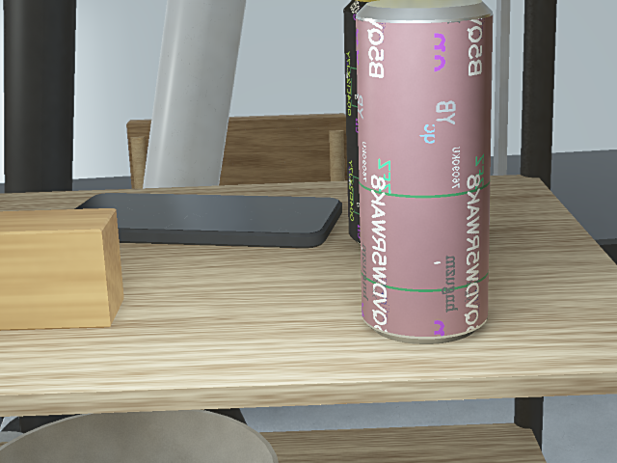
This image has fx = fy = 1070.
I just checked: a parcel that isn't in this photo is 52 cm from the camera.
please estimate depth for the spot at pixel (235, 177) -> 207.8 cm.
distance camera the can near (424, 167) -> 41 cm.
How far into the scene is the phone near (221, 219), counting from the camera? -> 58.8 cm.
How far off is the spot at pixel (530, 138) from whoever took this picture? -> 67.7 cm.
